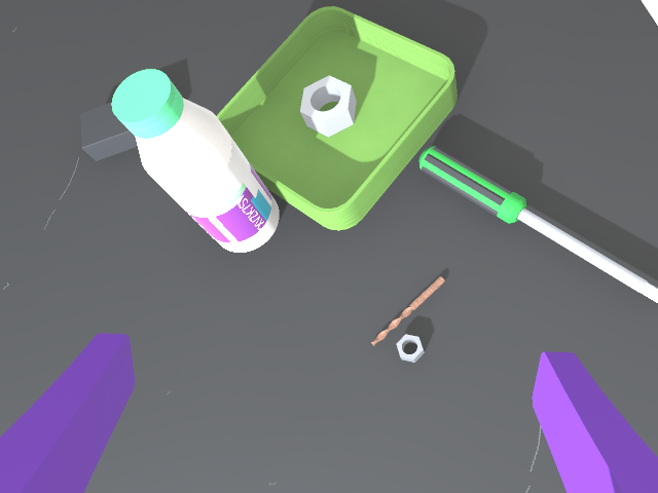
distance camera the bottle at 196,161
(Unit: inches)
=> 11.9 inches
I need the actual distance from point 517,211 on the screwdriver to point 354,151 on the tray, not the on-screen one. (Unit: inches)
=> 4.4 inches
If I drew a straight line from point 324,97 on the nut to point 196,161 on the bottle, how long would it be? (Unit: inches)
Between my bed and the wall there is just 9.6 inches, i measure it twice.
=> 5.4 inches
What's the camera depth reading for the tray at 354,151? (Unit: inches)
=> 15.5 inches
